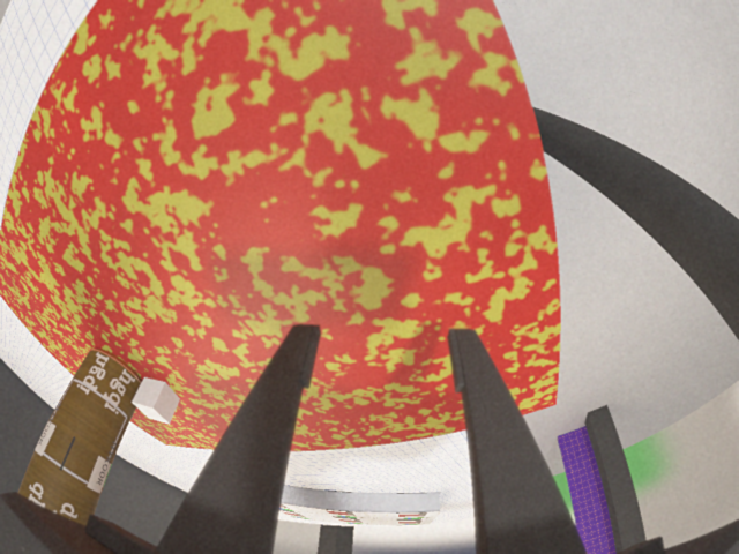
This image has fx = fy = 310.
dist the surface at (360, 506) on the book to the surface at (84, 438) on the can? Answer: roughly 303 mm
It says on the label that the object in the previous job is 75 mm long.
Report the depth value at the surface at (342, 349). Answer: roughly 127 mm
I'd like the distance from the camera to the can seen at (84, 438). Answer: roughly 108 mm
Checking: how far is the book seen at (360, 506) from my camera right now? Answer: roughly 295 mm
